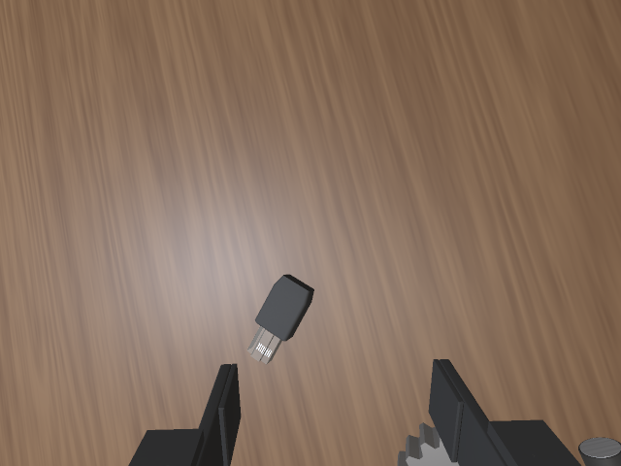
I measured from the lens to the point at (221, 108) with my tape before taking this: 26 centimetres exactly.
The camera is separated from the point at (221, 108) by 26 centimetres.
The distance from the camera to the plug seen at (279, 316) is 22.2 centimetres.
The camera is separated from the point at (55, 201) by 29.6 centimetres.
